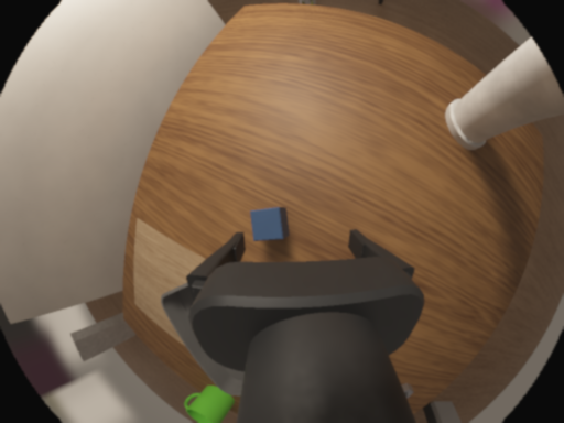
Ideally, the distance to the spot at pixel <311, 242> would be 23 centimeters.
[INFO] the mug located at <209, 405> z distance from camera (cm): 25.6
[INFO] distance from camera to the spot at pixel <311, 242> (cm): 26.8
